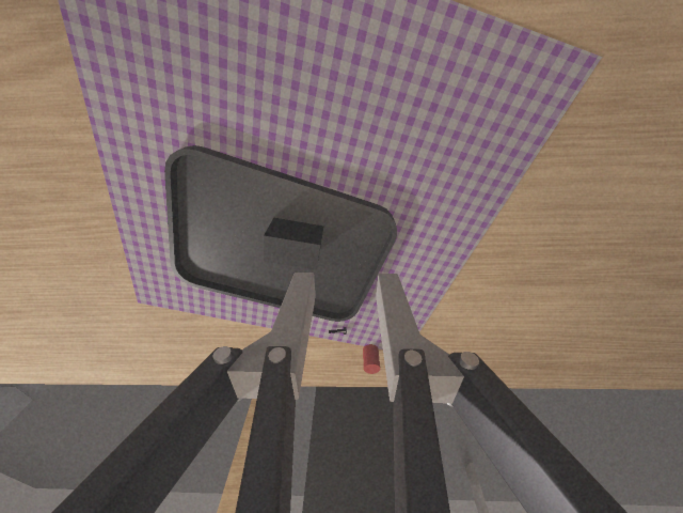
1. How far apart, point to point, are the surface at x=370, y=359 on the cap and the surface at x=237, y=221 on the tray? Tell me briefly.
approx 242mm
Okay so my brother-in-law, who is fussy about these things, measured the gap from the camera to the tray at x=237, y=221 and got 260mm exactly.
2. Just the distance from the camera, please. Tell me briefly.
The depth is 260mm.
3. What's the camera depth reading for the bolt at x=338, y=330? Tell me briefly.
345mm from the camera.
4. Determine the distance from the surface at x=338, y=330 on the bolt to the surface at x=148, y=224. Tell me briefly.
It comes to 249mm.
